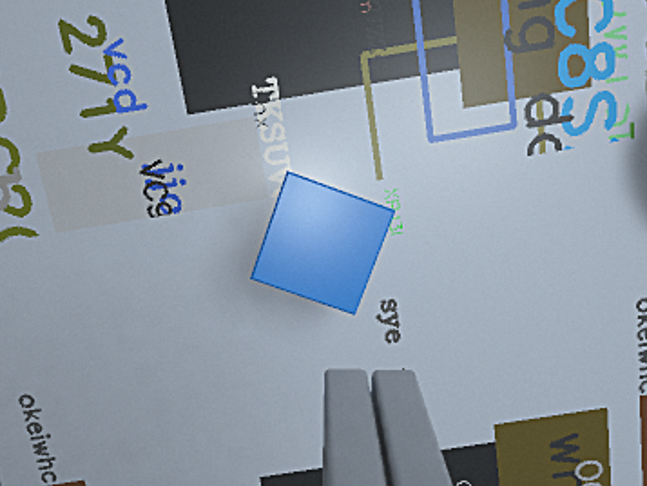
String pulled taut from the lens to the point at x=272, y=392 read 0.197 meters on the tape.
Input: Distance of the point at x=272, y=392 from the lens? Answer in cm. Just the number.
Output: 19.7
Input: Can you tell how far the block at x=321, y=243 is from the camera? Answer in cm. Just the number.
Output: 15.4
